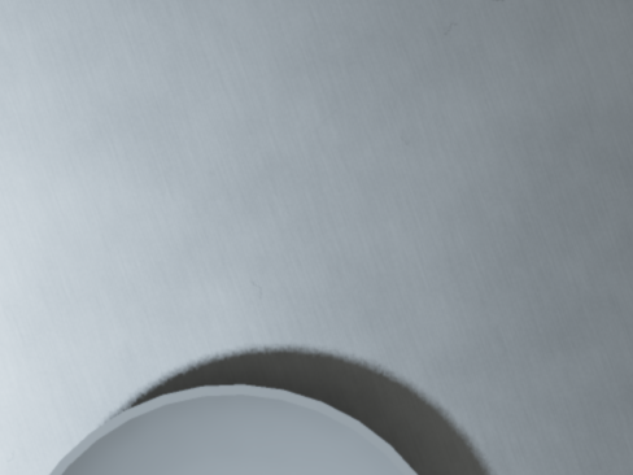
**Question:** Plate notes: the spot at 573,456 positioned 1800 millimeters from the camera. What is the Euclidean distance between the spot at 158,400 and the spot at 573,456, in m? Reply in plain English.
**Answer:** Going straight from the spot at 158,400 to the spot at 573,456 covers 0.17 metres.

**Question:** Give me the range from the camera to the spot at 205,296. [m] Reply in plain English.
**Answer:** The distance from the camera to the spot at 205,296 is 1.79 metres.

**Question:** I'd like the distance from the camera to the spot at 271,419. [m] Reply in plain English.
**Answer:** The scene depth at the spot at 271,419 is 1.77 metres.

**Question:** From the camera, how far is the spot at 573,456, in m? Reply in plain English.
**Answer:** The range from the camera to the spot at 573,456 is 1.8 metres.

